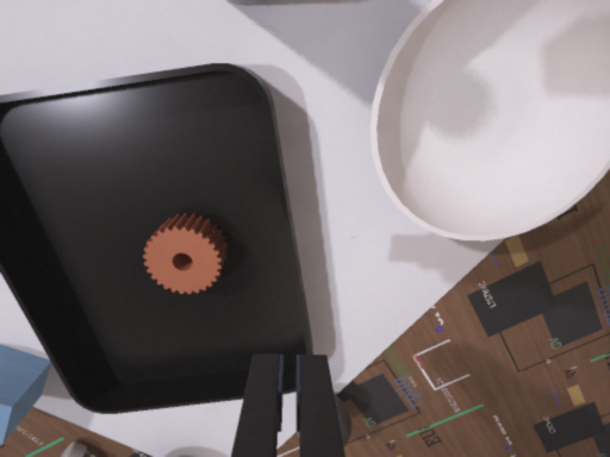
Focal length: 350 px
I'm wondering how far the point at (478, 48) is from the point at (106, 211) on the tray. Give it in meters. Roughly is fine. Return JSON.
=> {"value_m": 0.23}
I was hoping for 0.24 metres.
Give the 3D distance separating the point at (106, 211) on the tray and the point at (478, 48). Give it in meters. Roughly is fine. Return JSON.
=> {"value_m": 0.23}
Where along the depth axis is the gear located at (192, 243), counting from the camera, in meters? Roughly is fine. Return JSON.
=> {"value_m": 0.2}
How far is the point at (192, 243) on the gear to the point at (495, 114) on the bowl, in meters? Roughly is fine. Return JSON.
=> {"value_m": 0.19}
